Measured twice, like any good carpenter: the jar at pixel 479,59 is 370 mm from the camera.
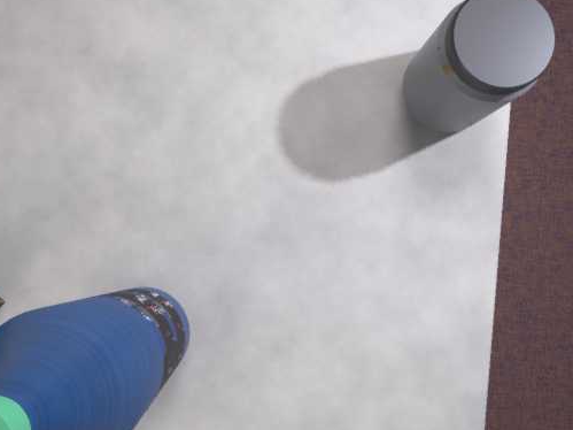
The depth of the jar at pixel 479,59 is 370 mm.
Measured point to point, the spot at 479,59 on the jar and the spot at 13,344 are 330 mm apart.
